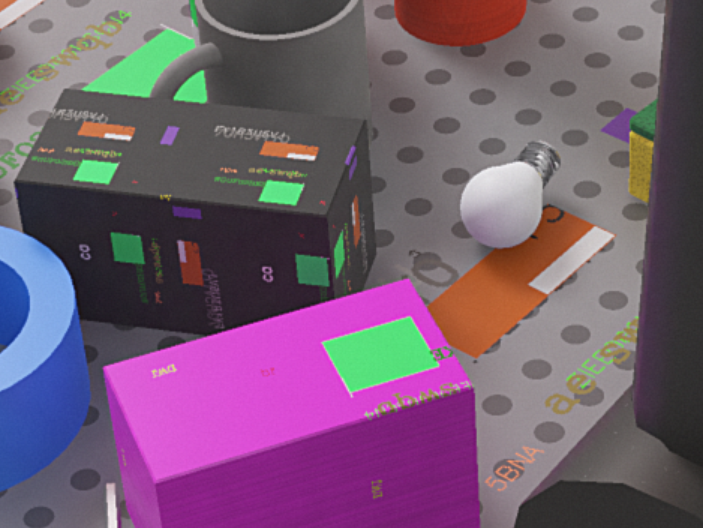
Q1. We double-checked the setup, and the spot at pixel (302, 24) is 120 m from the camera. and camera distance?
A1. That 120 m doesn't fit this picture. I'd estimate 115.7 centimeters.

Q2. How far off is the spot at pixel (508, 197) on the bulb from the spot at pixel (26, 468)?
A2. My estimate is 22.3 centimeters.

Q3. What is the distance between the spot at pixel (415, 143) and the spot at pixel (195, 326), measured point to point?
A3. I'd say 14.8 centimeters.

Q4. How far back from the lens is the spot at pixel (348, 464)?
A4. Close to 92.5 centimeters.

